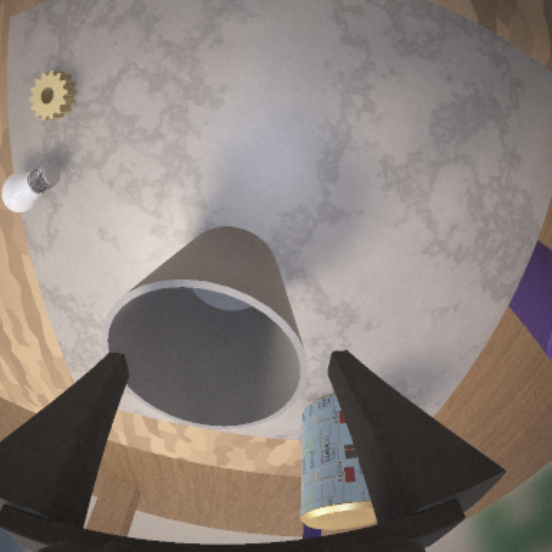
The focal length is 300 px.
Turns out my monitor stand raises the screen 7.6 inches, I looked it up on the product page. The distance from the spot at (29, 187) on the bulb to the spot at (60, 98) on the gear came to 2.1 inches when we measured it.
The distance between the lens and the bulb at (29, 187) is 4.8 inches.
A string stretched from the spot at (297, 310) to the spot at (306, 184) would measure 3 inches.
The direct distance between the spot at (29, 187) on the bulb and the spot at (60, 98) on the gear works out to 2.1 inches.
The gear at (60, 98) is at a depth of 4.2 inches.
